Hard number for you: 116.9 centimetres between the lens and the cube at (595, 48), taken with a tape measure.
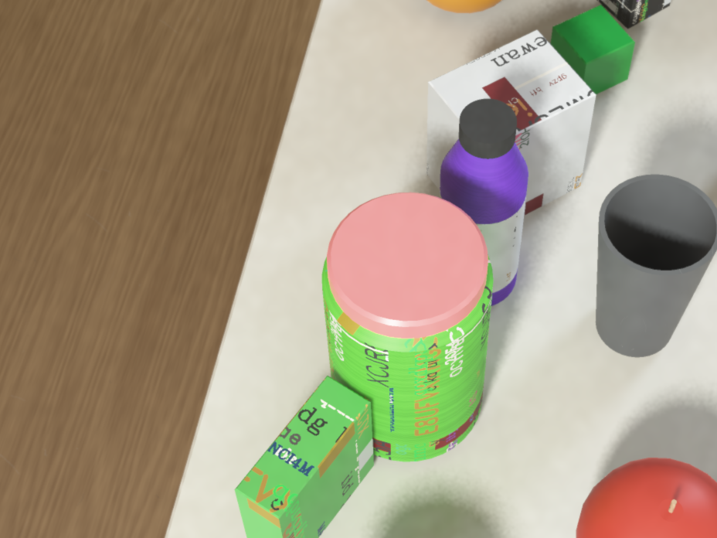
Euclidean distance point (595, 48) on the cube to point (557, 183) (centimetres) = 12.9
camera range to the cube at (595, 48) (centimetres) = 116.9
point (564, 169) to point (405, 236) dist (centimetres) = 26.5
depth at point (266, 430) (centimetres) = 104.1
